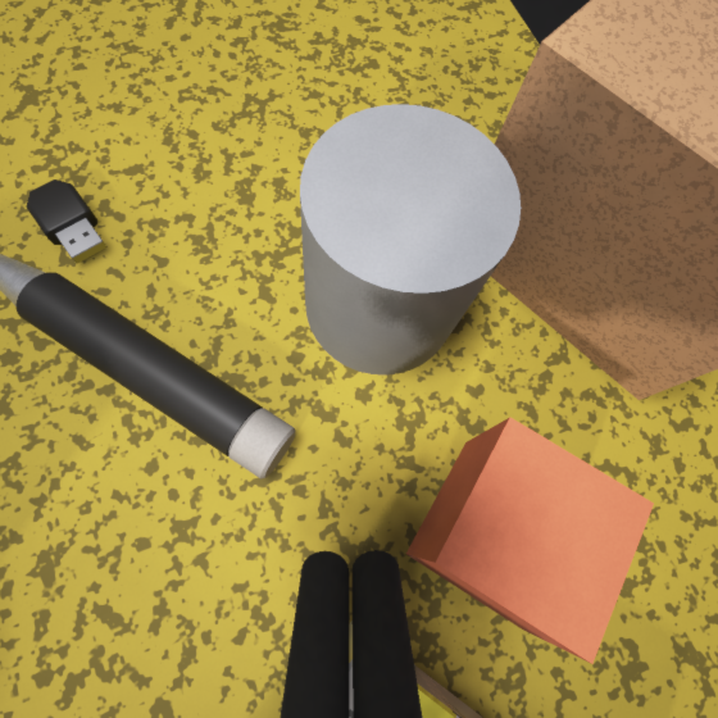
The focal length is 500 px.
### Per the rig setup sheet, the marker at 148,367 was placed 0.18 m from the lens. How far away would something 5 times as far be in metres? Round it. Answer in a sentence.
It works out to 0.9 m.

